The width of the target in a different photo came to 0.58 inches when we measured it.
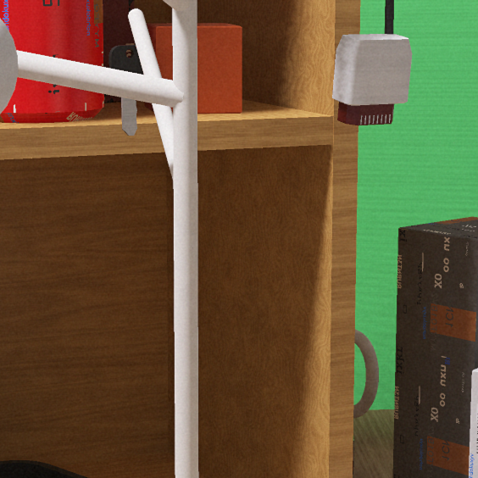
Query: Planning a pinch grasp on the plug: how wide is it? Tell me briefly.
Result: Approximately 1.2 inches.
